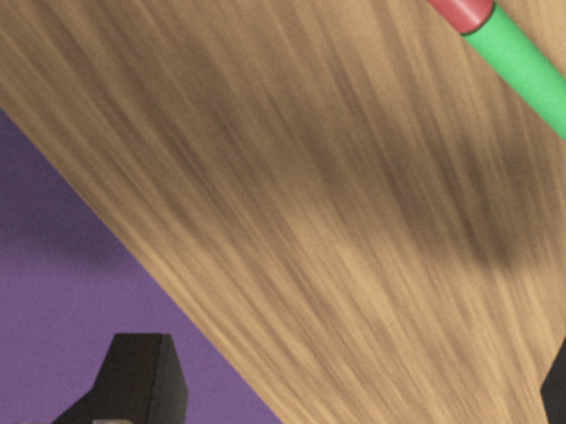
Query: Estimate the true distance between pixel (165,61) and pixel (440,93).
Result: approx. 50 millimetres
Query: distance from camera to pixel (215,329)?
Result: approx. 172 millimetres
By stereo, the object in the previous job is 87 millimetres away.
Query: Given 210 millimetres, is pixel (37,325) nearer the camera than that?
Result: yes
